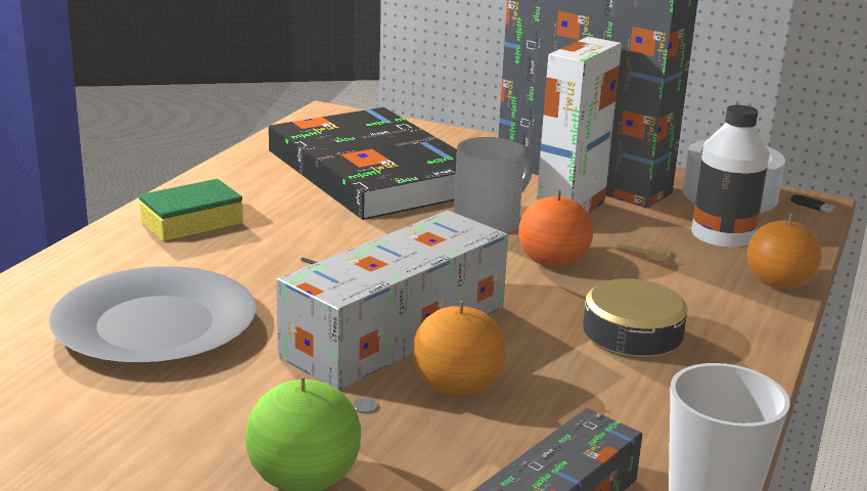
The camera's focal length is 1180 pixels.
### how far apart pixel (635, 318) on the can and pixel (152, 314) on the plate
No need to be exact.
About 16 in apart.

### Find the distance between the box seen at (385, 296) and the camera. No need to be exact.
Its depth is about 36 in.

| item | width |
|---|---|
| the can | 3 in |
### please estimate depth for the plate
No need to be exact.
It's 36 in away.

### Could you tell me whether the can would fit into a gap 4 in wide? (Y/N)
Y

